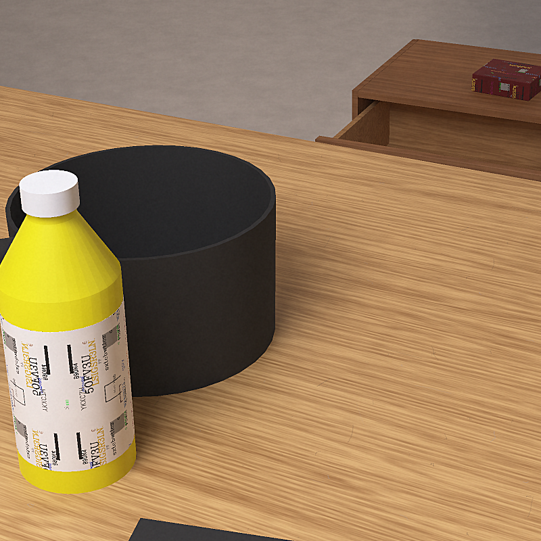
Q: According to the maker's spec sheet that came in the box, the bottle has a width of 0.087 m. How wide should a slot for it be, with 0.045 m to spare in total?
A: 0.132 m
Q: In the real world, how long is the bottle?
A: 0.24 m
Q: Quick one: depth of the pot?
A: 1.306 m
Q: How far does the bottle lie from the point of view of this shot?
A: 0.972 m
